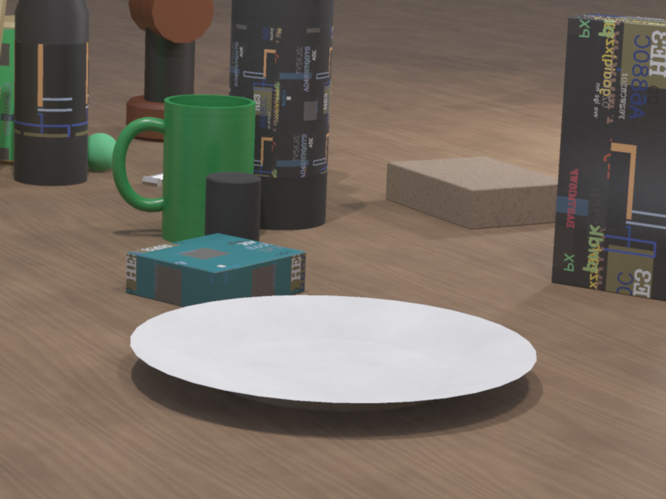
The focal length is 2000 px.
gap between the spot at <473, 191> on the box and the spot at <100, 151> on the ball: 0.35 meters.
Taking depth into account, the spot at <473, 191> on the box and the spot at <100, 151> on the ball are 0.35 meters apart.
